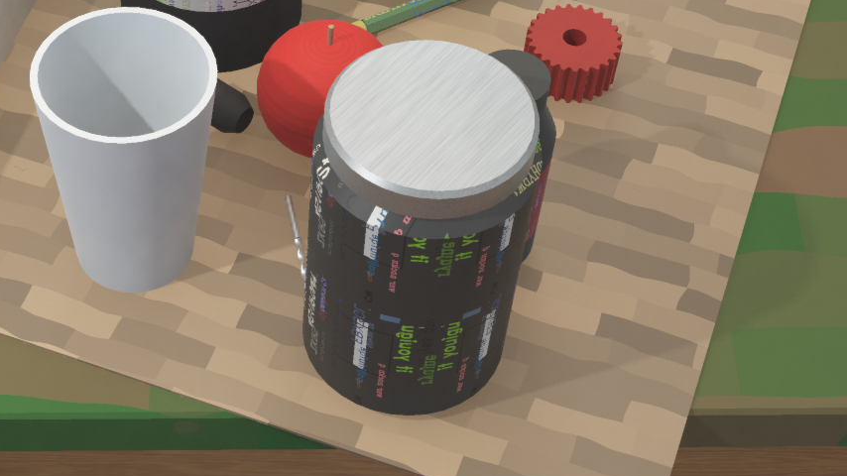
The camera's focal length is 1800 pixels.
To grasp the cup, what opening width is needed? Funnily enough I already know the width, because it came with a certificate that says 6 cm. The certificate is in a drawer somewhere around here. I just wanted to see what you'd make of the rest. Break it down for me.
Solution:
Real size ~ 6.0 cm (your figure)
So the width is 6.0 cm.
